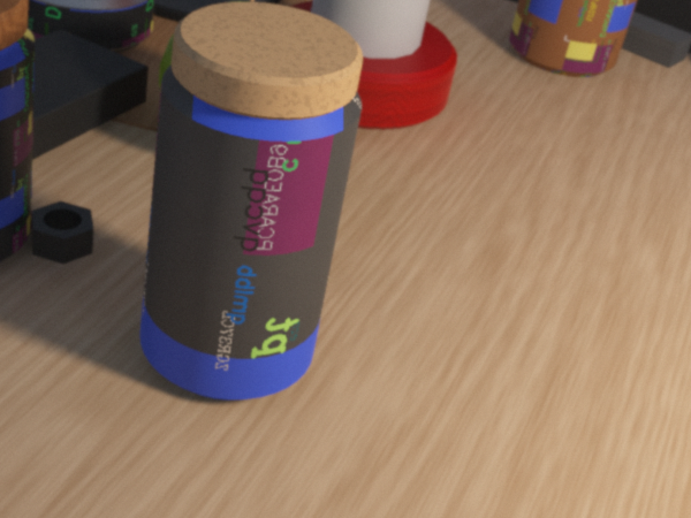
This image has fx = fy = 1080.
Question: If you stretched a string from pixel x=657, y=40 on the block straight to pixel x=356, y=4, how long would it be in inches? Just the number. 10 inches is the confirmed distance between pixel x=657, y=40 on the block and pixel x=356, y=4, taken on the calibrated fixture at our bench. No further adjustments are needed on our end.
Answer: 10

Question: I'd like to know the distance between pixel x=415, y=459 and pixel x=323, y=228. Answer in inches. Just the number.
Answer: 3.5

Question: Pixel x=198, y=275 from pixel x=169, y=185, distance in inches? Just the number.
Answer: 1.2

